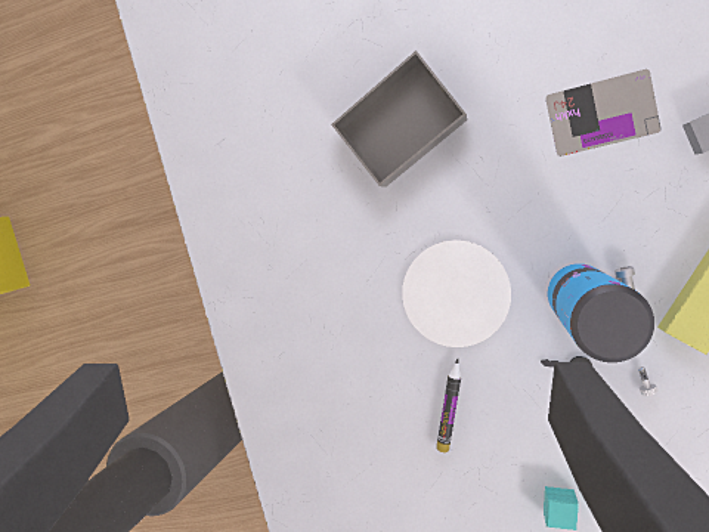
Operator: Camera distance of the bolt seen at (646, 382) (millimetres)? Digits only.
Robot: 475
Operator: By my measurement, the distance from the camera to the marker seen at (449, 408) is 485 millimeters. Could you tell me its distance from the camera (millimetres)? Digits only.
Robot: 485
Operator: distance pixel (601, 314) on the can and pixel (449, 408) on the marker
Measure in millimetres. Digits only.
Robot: 187
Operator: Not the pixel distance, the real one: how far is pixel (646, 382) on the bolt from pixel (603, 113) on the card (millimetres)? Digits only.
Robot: 222
